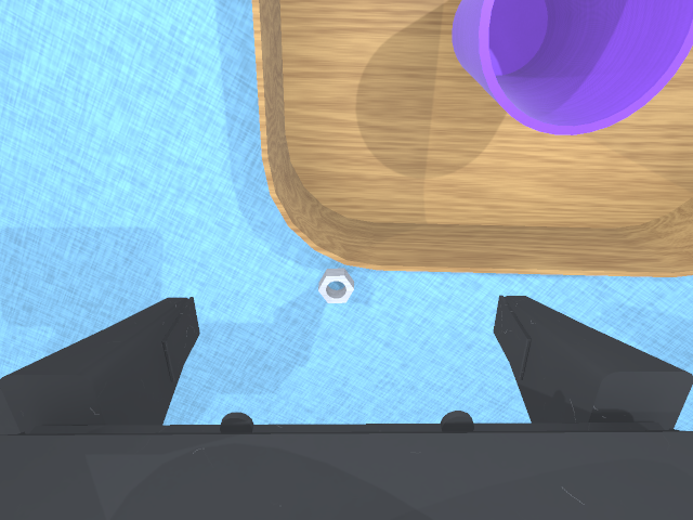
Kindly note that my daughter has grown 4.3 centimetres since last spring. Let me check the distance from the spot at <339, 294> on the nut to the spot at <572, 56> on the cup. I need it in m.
0.171 m
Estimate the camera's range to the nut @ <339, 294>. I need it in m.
0.273 m
